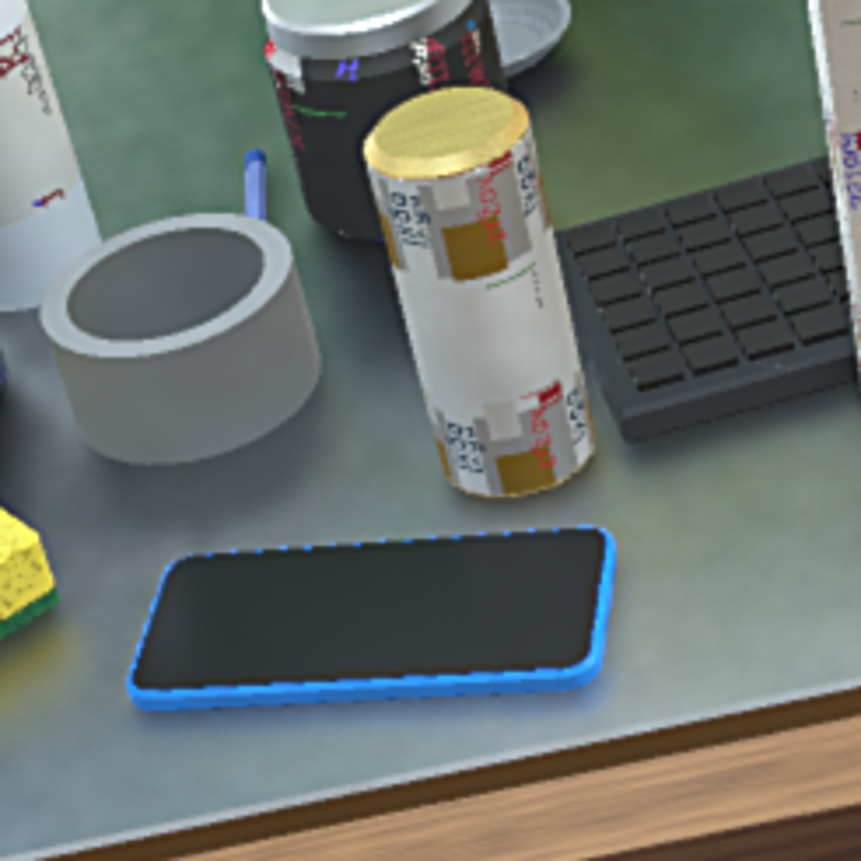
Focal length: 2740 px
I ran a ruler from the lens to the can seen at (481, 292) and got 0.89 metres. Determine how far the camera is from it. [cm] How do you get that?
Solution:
Depth ≈ 89.0 cm (given)
There's nothing to calculate: the depth is 89.0 cm.
